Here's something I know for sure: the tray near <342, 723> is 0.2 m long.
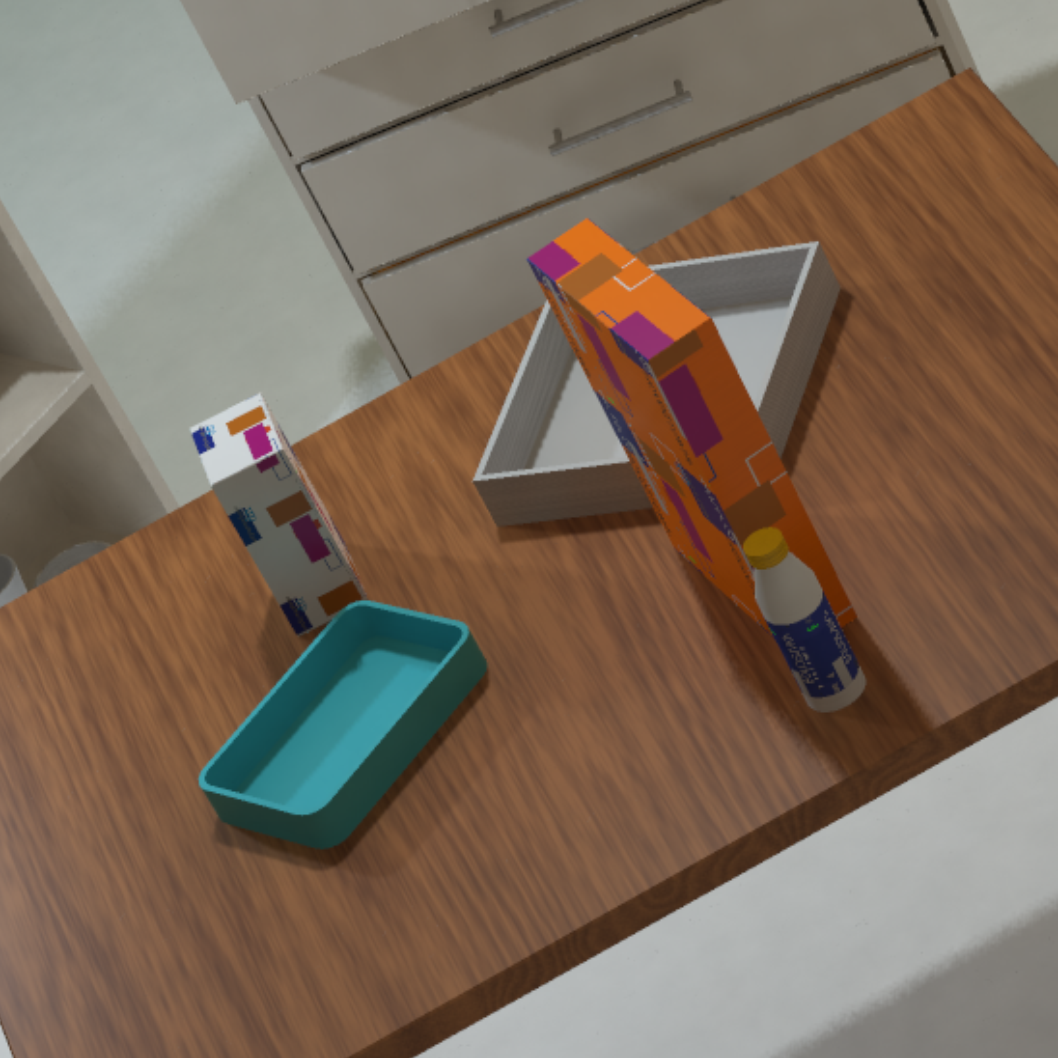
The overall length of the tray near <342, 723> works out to 0.2 m.
